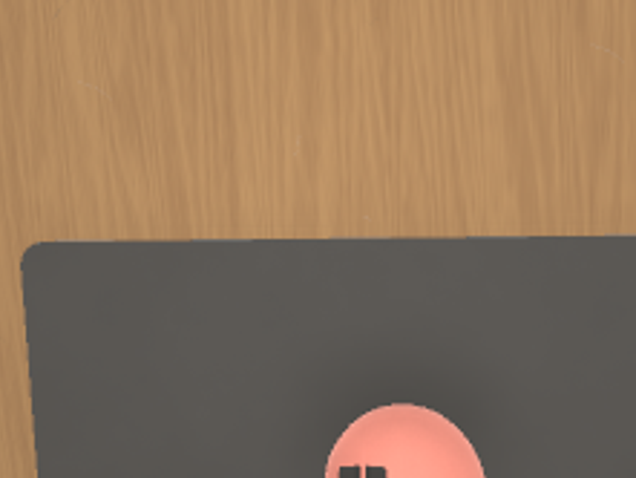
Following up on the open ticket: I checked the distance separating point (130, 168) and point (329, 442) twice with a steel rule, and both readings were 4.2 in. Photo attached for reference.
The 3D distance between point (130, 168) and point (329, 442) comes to 4.2 in.
